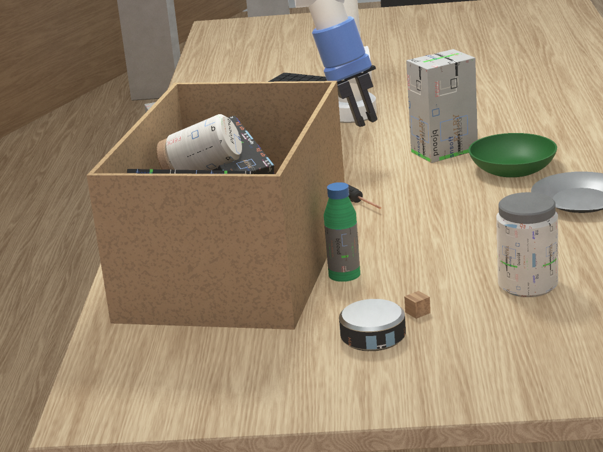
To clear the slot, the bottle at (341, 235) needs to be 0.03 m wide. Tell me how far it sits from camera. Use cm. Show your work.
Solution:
Actual span ~ 4.4 cm
Endpoints: (325, 233), (357, 230)
Span in pixels = sqrt((357 - 325)**2 + (233 - 230)**2) = 32 px
Focal length ~ 1300 px
Depth = focal length * actual span / span in pixels = 1300 * 4.4 / 32 = 178.8 cm
